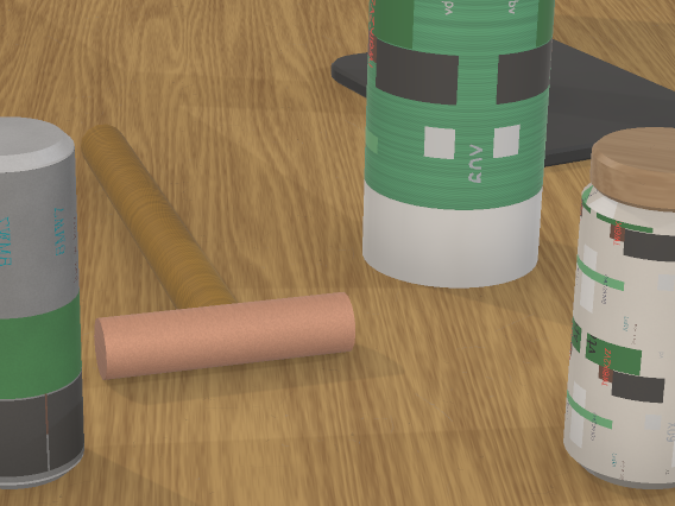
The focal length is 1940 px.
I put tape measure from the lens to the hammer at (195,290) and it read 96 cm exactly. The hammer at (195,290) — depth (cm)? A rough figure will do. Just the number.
96
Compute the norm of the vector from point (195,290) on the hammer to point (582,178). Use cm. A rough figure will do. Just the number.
34
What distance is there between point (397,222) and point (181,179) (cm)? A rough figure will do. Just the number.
20
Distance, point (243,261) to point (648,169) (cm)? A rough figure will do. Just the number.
34
